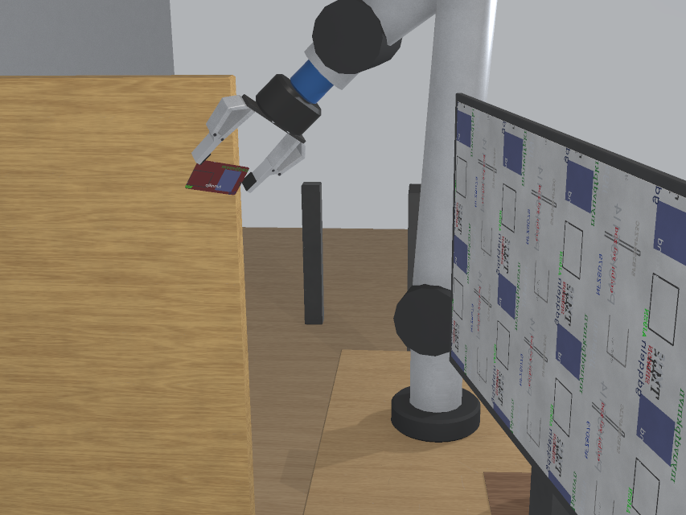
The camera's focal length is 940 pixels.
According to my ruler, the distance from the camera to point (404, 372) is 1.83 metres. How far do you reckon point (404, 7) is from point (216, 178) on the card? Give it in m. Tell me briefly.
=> Straight line: 0.44 metres.
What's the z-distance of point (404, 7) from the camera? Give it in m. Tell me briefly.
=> 1.43 metres from the camera.
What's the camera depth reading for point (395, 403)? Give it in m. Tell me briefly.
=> Depth: 1.61 metres.
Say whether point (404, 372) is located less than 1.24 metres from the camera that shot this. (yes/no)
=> no
